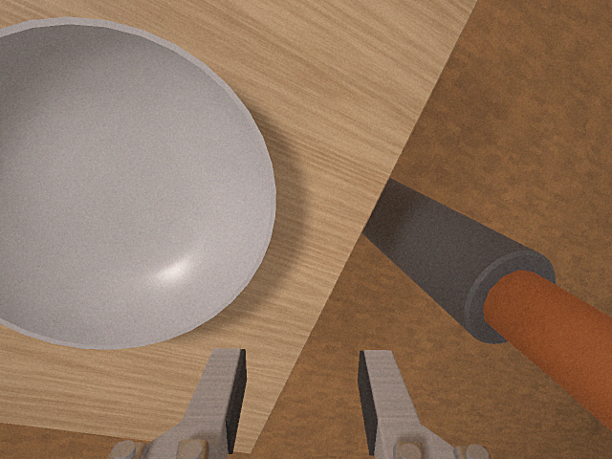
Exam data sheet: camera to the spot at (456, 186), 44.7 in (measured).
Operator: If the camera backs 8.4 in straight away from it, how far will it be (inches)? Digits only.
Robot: 53.1
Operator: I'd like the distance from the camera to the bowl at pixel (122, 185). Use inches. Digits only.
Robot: 9.5
